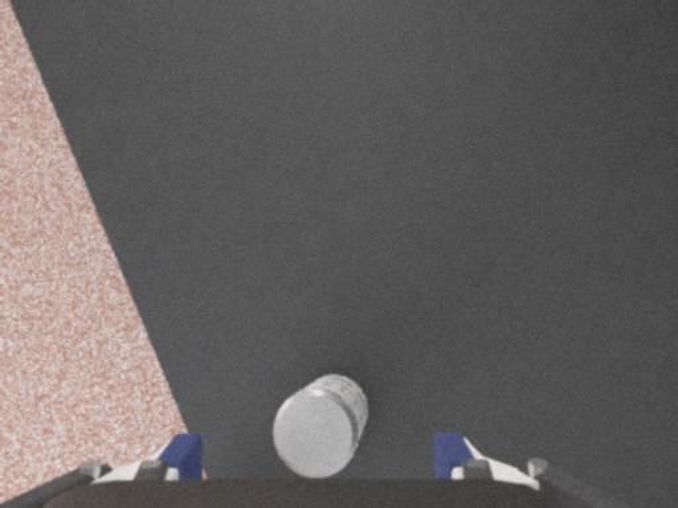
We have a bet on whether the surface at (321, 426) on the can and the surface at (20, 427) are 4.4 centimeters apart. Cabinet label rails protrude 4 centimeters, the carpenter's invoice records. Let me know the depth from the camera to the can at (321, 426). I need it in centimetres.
roughly 38.8 centimetres
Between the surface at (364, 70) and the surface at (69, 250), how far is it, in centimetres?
roughly 123.8 centimetres
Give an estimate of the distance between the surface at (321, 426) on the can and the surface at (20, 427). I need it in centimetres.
roughly 139.4 centimetres
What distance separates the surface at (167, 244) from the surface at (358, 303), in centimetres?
roughly 21.8 centimetres
